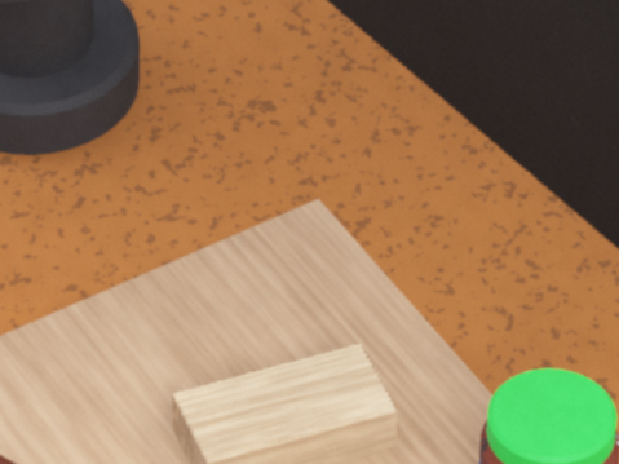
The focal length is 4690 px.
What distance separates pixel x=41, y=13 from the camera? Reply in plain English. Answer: Somewhere near 2.3 meters.
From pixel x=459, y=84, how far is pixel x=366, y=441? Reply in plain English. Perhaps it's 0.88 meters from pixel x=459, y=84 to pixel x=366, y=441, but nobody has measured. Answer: ~0.5 meters
